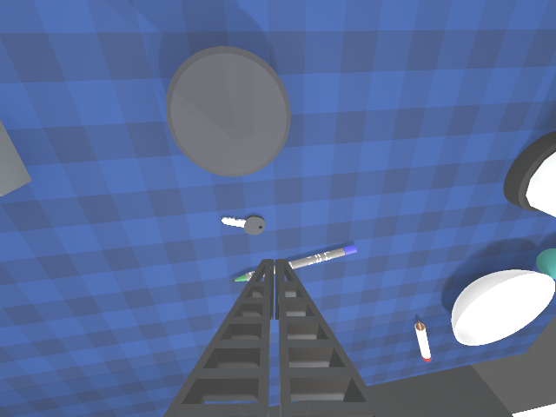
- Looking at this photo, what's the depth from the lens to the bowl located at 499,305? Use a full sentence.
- The camera is separated from the bowl located at 499,305 by 382mm.
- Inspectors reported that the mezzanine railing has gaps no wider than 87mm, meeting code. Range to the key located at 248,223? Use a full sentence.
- Along the camera's viewing axis, the key located at 248,223 is 242mm out.
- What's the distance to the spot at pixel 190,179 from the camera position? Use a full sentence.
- The distance from the camera to the spot at pixel 190,179 is 215mm.
